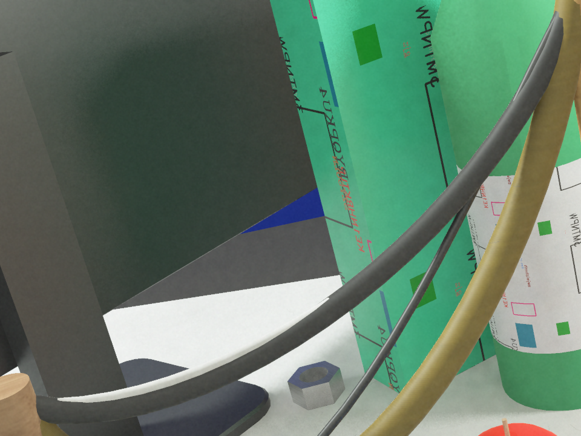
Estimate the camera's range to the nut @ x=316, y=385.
Around 29.4 inches.
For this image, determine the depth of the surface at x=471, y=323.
Around 15.4 inches.
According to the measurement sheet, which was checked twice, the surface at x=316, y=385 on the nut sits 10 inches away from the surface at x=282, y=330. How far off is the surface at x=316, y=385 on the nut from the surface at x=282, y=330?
10 inches.
